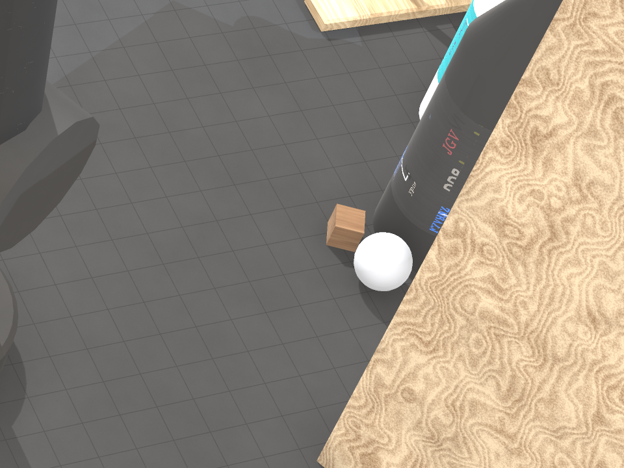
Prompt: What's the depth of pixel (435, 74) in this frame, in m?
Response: 2.09m.

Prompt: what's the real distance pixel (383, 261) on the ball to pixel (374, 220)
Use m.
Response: 0.07m.

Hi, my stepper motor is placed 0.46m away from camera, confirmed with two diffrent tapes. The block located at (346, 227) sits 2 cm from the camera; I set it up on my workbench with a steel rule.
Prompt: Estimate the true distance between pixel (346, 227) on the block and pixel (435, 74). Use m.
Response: 0.16m.

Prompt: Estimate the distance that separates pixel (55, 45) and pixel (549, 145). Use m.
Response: 0.53m.

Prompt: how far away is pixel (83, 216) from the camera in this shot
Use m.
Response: 1.95m.

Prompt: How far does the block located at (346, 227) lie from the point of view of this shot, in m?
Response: 2 cm can't be right. It looks like about 1.99m.

